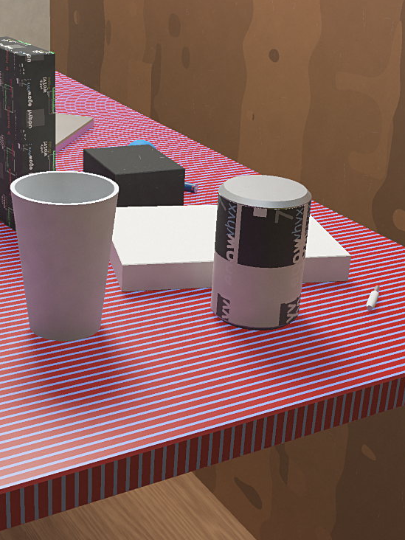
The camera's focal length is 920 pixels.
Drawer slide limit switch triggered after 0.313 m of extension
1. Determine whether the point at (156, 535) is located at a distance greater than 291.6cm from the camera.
no
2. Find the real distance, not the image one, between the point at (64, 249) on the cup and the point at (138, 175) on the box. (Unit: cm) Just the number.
30.6
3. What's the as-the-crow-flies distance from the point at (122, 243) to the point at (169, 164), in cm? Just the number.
19.2
